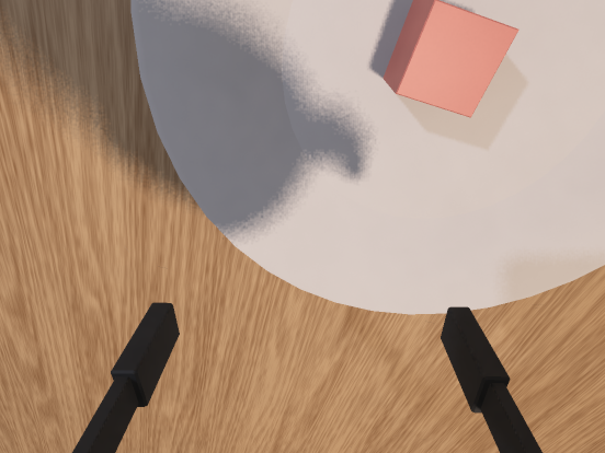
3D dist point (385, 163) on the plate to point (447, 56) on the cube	2.4 inches
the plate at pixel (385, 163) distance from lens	6.8 inches
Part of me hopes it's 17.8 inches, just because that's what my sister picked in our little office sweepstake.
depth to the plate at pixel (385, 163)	6.8 inches
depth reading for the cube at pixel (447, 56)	4.6 inches
